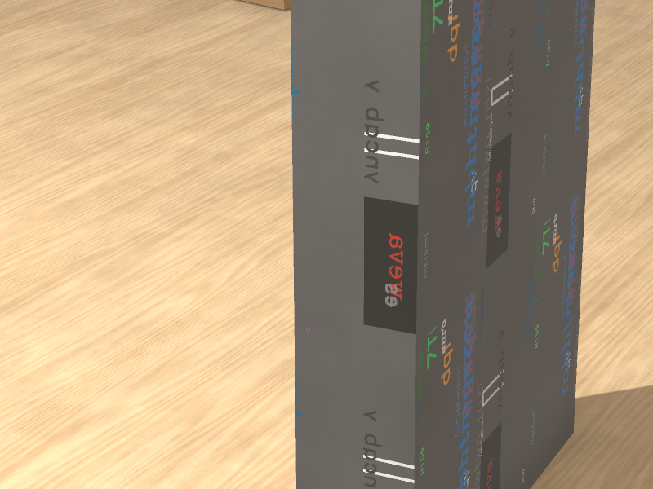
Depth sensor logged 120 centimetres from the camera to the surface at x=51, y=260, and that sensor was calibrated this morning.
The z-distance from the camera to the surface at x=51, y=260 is 120 centimetres.
